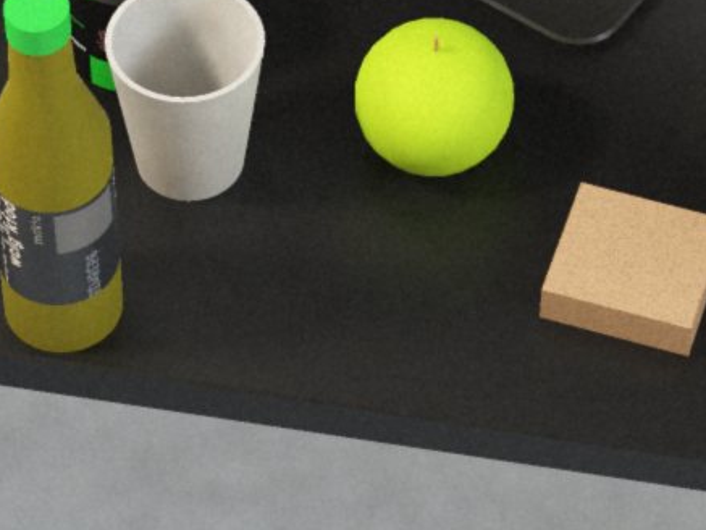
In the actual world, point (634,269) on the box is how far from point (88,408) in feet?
3.6 ft
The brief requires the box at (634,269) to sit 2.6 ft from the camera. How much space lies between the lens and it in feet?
6.4 ft
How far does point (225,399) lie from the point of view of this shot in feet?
6.4 ft
